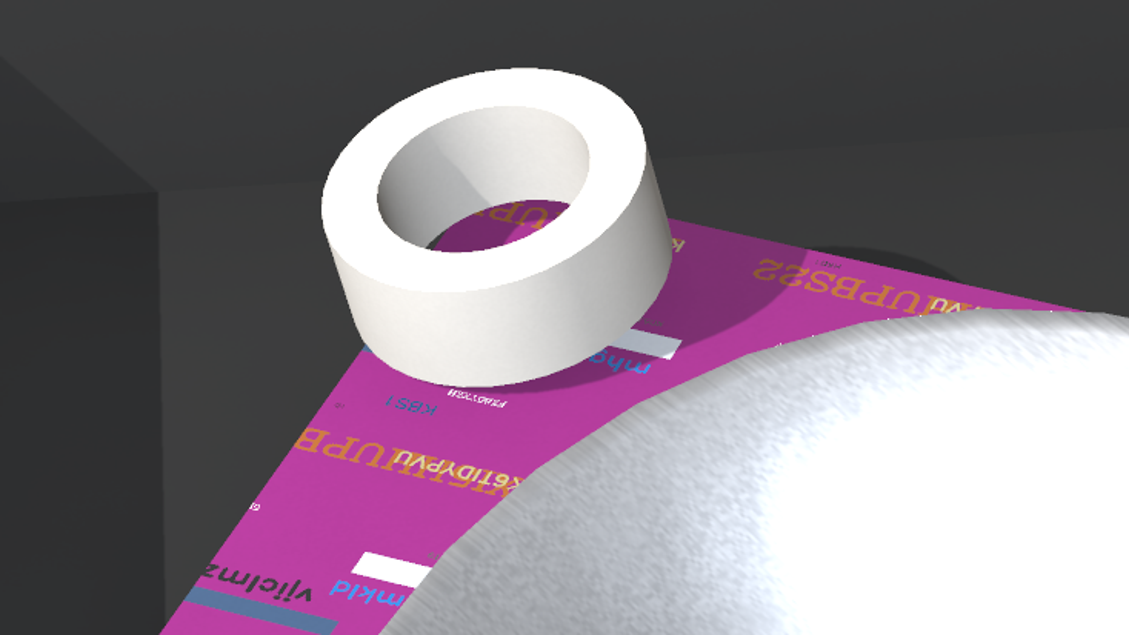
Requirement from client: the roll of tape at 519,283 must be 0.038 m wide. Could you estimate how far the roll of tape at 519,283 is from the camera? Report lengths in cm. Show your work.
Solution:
True span ~ 4.7 cm
Edge pixels: (339, 271), (655, 183)
Span in the image = sqrt((655 - 339)**2 + (271 - 183)**2) = 328 px
Focal length ~ 6500 px
Depth = focal length * true span / span in the image = 6500 * 4.7 / 328 = 93.1 cm
